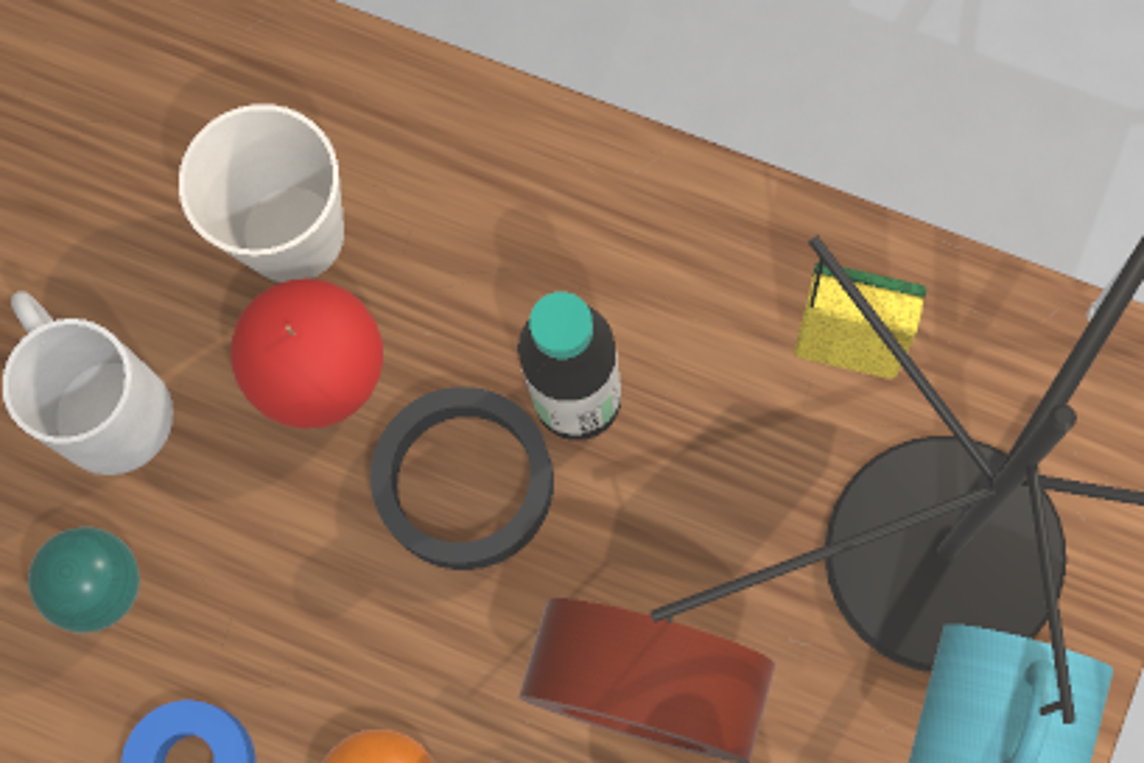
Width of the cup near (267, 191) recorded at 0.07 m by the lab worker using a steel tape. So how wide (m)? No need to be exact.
0.07 m.

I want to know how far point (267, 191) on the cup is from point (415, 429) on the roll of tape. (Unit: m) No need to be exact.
About 0.14 m.

